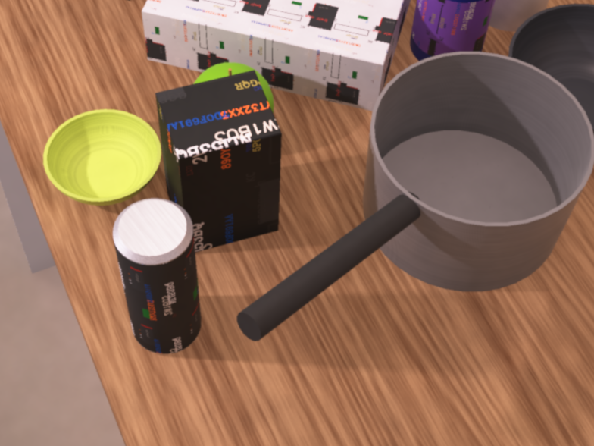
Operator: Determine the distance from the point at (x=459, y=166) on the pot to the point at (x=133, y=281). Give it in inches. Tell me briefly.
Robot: Looks like 12.8 inches.
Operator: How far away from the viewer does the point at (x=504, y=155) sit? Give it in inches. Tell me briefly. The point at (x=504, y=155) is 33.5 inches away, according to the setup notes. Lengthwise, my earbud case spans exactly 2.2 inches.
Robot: It's 33.5 inches away.
